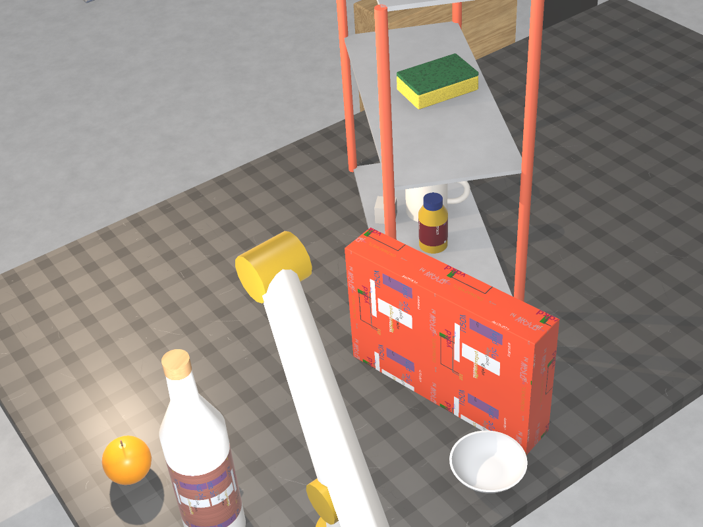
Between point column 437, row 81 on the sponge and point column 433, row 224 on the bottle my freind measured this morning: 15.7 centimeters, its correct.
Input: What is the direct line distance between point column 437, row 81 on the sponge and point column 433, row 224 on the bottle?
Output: 15.7 centimeters.
